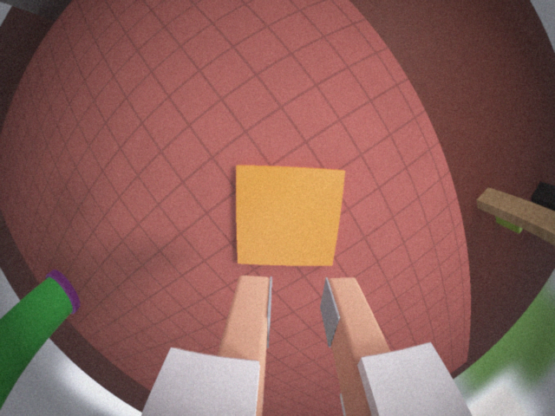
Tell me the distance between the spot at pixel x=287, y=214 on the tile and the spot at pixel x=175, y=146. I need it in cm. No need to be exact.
That's roughly 13cm.
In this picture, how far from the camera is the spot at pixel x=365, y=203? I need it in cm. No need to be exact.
About 21cm.
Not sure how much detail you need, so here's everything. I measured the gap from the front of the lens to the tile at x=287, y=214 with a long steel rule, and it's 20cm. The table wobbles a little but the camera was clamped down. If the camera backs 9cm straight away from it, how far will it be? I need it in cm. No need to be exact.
That comes to 29cm.
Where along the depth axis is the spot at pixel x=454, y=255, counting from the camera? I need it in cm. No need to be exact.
The camera is 23cm from the spot at pixel x=454, y=255.
